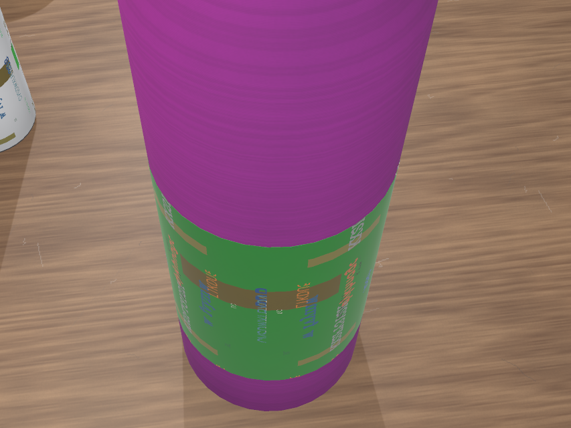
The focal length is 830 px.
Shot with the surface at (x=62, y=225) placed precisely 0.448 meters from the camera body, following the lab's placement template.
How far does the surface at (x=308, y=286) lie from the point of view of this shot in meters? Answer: 0.291
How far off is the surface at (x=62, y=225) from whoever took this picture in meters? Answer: 0.448
